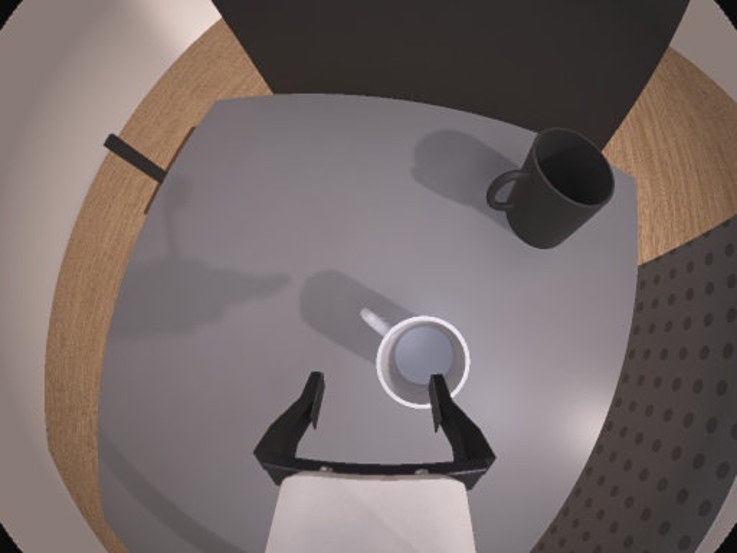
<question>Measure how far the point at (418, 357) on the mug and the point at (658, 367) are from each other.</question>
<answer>About 20.8 inches.</answer>
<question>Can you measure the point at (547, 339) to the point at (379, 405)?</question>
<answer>Estimated: 8 inches.</answer>
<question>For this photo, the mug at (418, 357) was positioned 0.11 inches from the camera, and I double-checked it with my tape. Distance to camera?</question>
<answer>That 0.11 inches doesn't fit this picture. I'd estimate 11.1 inches.</answer>
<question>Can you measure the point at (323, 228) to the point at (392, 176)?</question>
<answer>I'd say 4.4 inches.</answer>
